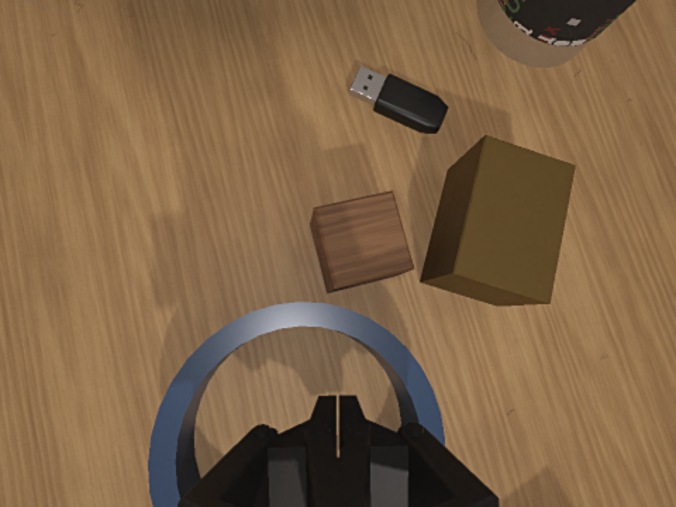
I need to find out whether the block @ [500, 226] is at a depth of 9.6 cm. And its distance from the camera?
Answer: Close to 13.3 cm.
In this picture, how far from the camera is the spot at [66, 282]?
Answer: The camera is 14.5 cm from the spot at [66, 282].
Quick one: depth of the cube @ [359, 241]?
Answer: Looks like 13.2 cm.
